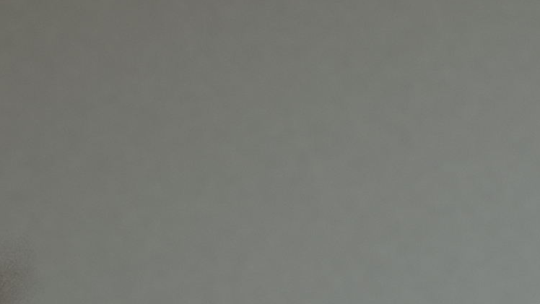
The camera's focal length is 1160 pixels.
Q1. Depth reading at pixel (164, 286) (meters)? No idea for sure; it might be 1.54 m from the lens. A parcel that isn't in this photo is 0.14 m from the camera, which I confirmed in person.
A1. 1.91

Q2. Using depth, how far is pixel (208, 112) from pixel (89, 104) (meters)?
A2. 0.24

